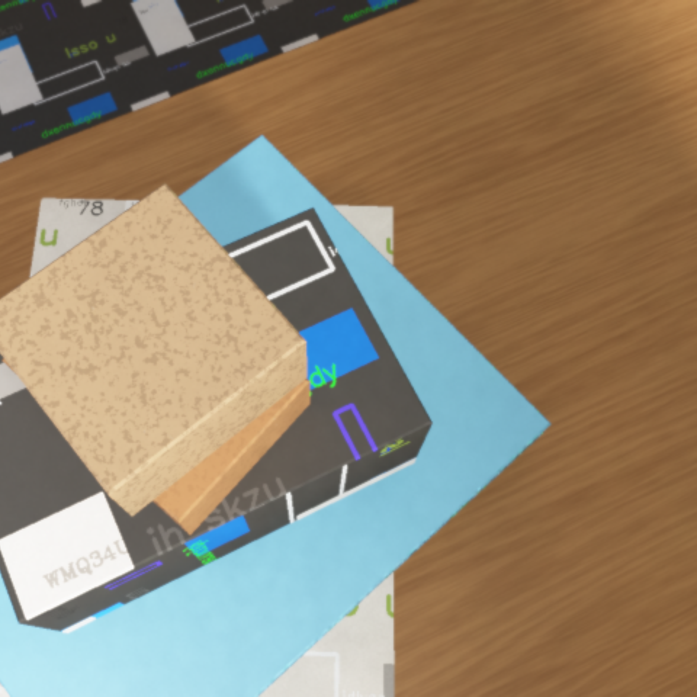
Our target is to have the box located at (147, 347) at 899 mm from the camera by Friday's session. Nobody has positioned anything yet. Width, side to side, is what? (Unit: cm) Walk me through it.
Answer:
Depth ≈ 23.4 cm
Opposite edges: (51, 418), (243, 270)
Size in the image = √((243 - 51)² + (418 - 270)²) = 242 px
Focal length ≈ 910 px
True size = depth × size in the image / focal length = 23.4 × 242 / 910 = 6.2 cm
